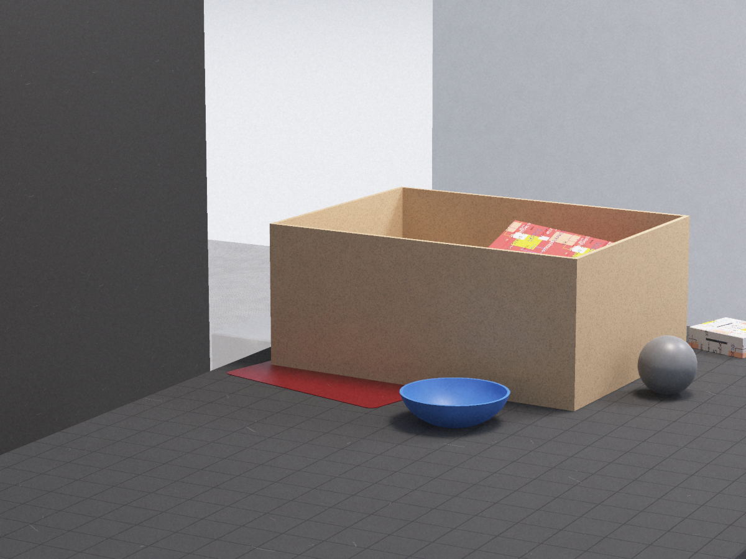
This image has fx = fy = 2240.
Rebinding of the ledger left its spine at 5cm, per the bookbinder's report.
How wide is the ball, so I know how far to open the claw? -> 6cm.
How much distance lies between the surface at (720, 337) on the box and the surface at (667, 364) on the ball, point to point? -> 24cm.
